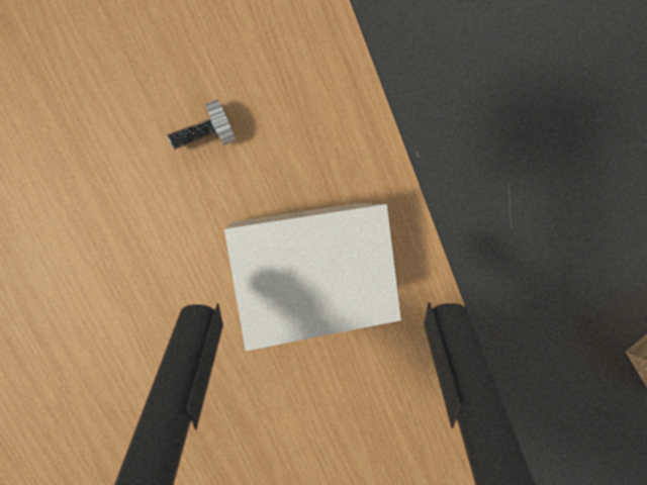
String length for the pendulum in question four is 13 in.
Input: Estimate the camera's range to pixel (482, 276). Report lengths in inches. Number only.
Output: 8.8
